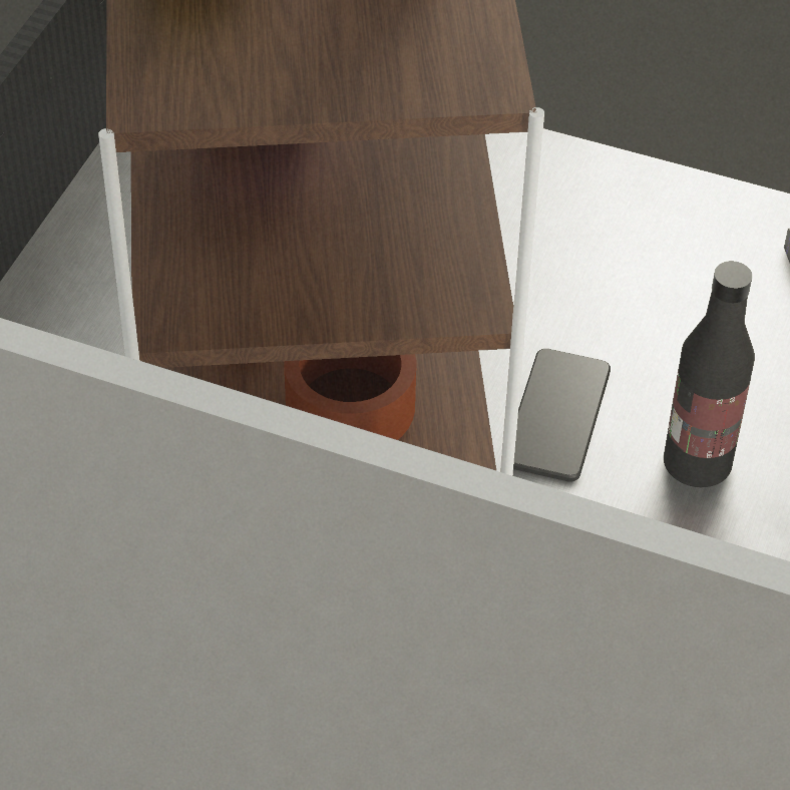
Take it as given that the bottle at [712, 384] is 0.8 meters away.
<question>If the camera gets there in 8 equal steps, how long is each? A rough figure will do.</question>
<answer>Going by the figure you gave, it's 0.1 meters.</answer>
